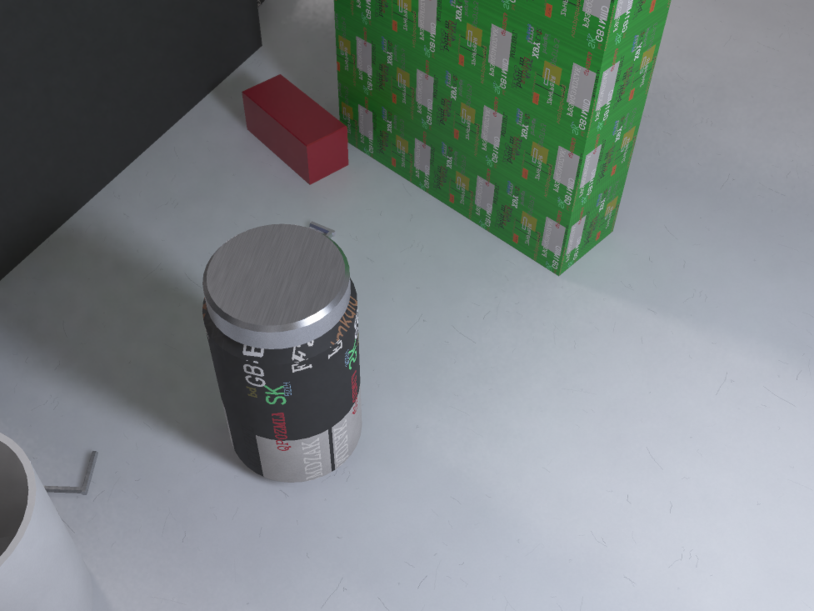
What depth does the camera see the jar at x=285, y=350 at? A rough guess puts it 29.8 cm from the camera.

38.5 cm

